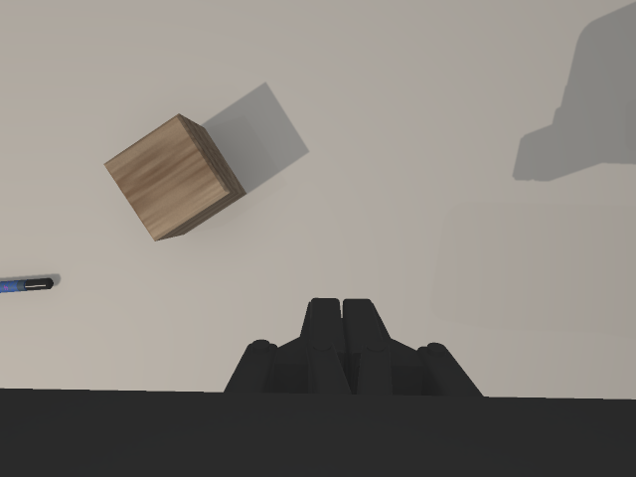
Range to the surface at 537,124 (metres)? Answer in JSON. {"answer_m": 0.248}
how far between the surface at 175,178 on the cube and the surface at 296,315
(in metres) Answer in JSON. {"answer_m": 0.109}
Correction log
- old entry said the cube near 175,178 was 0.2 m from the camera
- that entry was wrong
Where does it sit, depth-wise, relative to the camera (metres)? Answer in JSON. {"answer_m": 0.211}
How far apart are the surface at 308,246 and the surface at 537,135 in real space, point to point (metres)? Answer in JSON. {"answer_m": 0.149}
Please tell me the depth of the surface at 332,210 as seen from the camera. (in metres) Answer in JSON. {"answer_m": 0.256}
